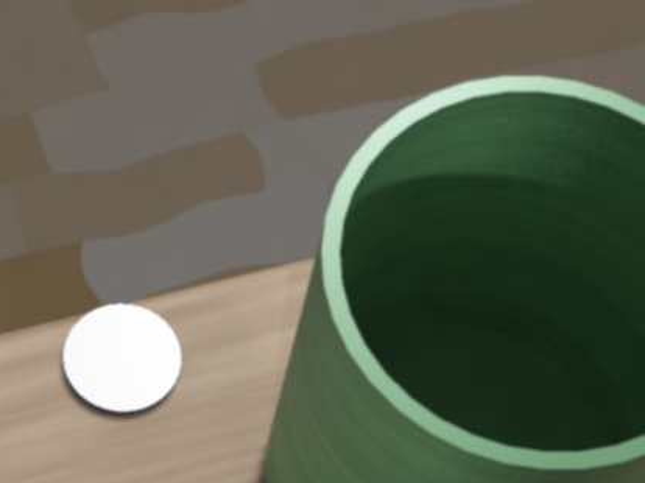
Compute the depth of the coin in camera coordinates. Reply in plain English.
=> 0.515 m.
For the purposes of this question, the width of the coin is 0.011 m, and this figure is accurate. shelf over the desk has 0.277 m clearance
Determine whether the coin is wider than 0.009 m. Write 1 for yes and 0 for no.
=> 1
